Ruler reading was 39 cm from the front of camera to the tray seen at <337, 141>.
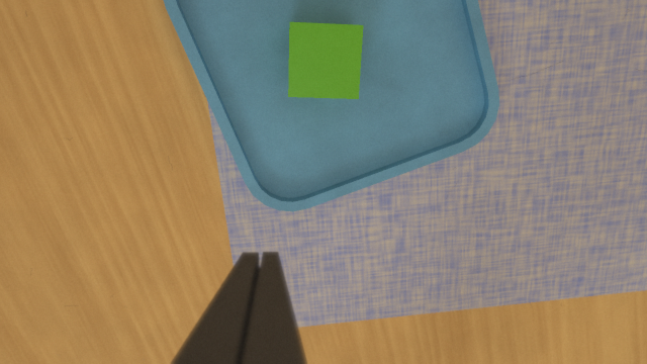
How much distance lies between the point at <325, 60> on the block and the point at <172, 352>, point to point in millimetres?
318 millimeters
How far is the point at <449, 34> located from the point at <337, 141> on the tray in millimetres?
122 millimeters
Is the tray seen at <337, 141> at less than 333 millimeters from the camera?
no
